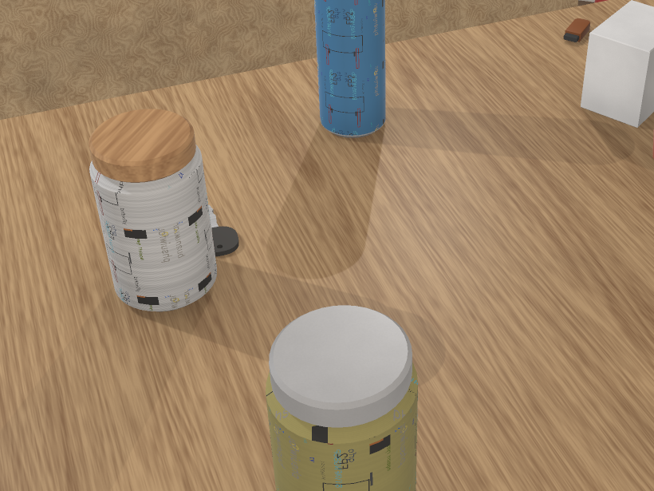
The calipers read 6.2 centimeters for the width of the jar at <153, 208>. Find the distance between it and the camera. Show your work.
Actual span: about 6.2 cm (from the question)
Endpoints: (100, 220), (206, 199)
Span in the image = sqrt((206 - 100)^2 + (220 - 199)^2) = 108 px
Focal length: about 1010 px
Distance = focal length * actual span / span in the image = 1010 * 6.2 / 108 = 58.0 cm
